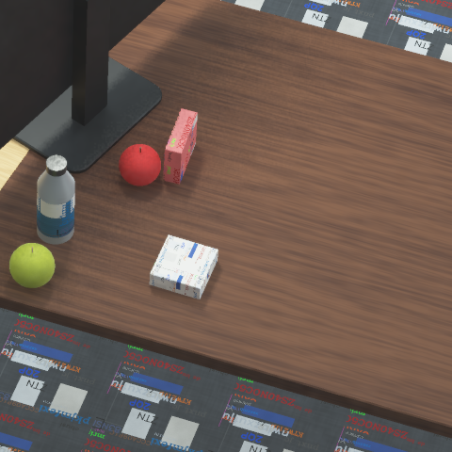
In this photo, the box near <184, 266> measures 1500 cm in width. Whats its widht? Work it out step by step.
1500 cm can't be right, so I'll go by the picture.
Depth ≈ 502.6 cm
Endpoints: (157, 259), (210, 275)
Size in the image = sqrt((210 - 157)^2 + (275 - 259)^2) = 55 px
Focal length ≈ 3470 px
Actual size = depth * size in the image / focal length = 502.6 * 55 / 3470 = 8.0 cm
